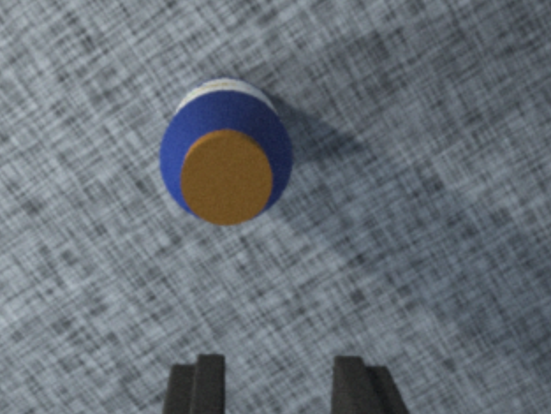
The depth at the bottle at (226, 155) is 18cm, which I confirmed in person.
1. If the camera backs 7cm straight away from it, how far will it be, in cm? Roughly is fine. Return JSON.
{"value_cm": 25}
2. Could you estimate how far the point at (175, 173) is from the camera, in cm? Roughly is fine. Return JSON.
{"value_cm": 20}
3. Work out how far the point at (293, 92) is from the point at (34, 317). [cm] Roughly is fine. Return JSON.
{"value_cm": 15}
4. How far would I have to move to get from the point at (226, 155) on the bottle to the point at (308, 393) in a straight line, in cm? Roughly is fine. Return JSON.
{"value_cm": 17}
